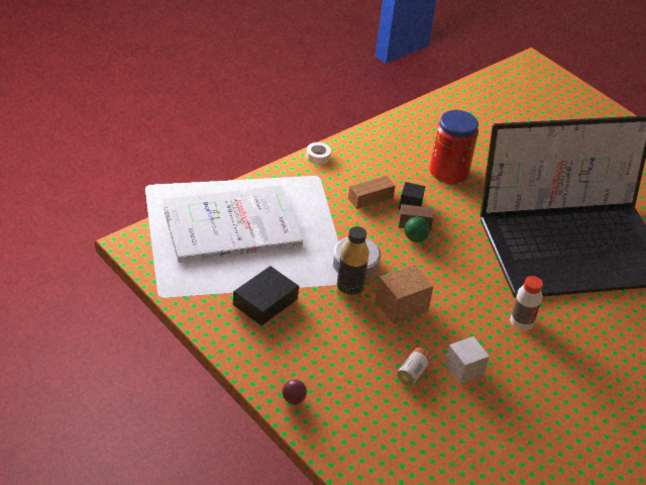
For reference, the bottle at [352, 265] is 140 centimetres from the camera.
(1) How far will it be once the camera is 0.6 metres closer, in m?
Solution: 0.8
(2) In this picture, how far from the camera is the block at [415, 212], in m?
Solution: 1.54
